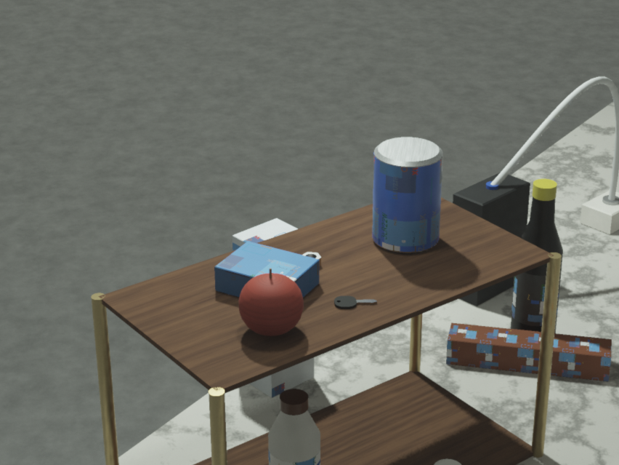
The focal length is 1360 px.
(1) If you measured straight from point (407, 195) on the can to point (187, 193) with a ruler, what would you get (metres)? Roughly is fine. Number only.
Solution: 2.7
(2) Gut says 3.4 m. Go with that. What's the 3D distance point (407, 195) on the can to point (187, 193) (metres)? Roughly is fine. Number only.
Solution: 2.7
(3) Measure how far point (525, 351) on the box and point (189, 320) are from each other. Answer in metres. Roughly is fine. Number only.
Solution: 0.6
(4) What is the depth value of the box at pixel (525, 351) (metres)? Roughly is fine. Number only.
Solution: 1.7
